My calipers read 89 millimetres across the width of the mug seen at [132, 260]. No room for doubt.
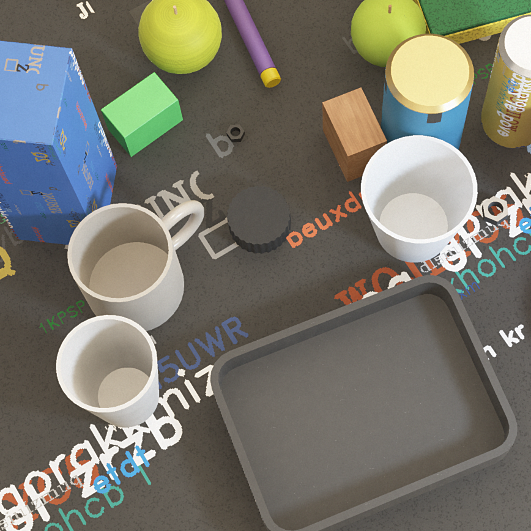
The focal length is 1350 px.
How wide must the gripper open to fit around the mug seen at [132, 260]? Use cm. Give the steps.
Physical size ≈ 8.9 cm (your figure)
No estimate is needed, so the answer is 8.9 cm.
